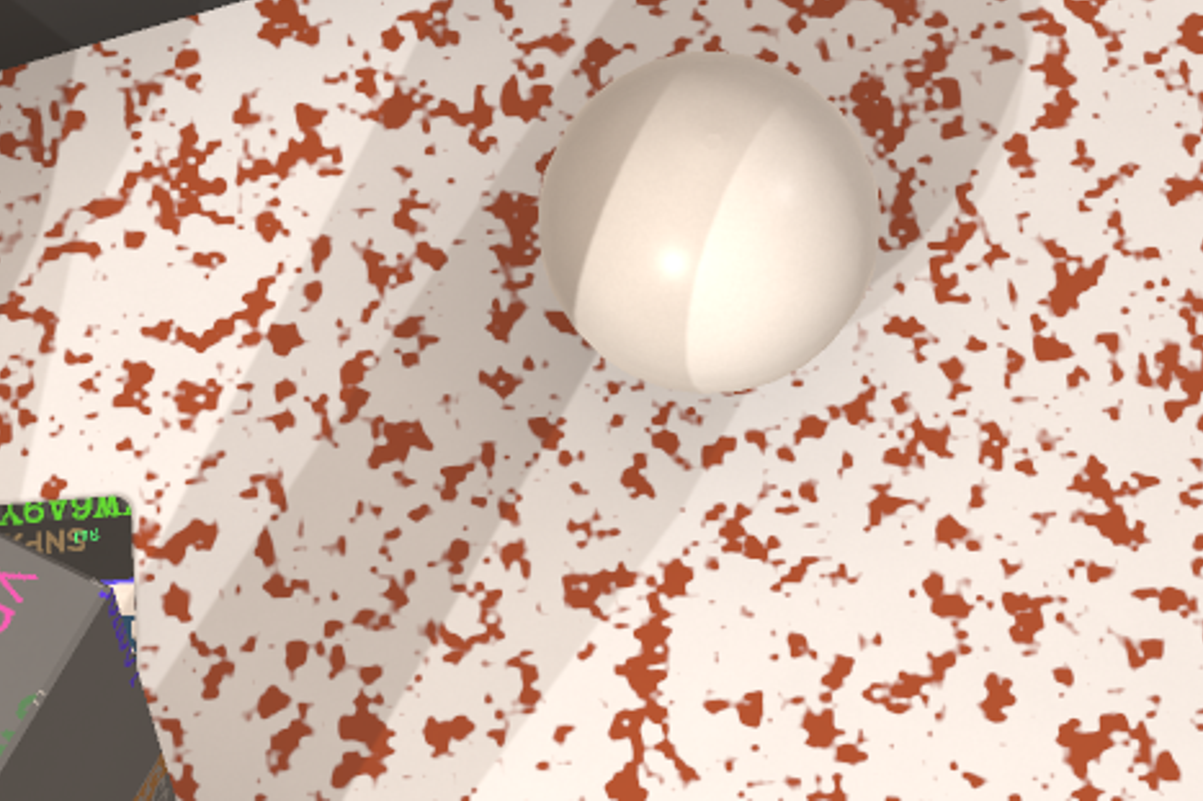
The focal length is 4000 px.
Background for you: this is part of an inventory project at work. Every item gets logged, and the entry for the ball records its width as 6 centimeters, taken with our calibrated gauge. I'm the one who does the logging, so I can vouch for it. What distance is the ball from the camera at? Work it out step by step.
True span ~ 6.0 cm, as given
Edges: (539, 222), (879, 222)
Span in the image = 879 - 539 = 340 px
Distance from the camera = focal length * true span / span in the image = 4000 * 6.0 / 340 = 70.6 cm
